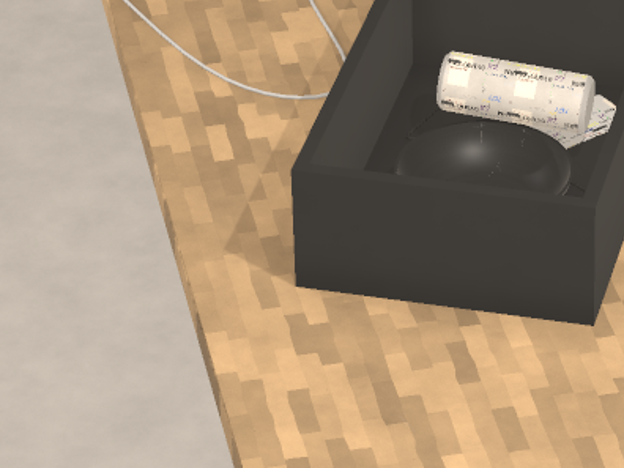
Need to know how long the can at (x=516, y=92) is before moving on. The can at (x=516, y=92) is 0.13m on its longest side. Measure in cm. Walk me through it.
True span ≈ 13.0 cm (as stated)
Answer: 13.0 cm
